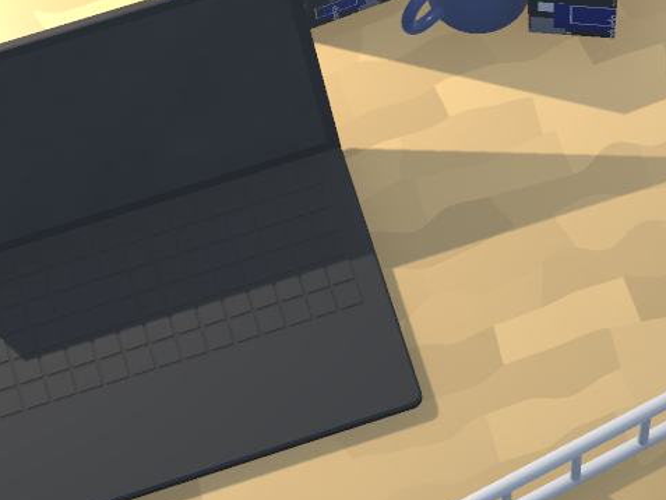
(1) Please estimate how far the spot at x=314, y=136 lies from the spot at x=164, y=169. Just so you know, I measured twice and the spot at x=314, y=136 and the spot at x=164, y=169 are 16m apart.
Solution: 16m can't be right. It looks like about 0.11m.
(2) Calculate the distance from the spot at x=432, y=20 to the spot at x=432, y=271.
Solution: Close to 0.19m.
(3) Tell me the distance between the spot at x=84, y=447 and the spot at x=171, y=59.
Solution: Roughly 0.28m in a straight line.
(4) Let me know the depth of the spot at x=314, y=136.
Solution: Depth: 1.87m.
